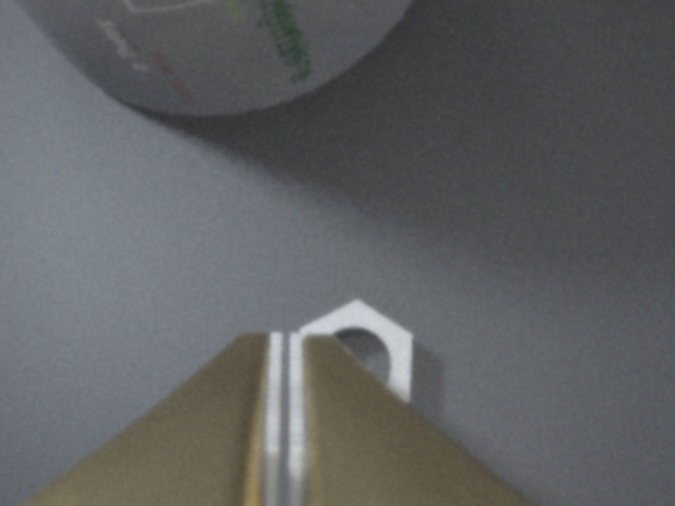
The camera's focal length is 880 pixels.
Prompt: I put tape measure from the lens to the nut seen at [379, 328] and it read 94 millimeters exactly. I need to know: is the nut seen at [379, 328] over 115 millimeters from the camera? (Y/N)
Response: N

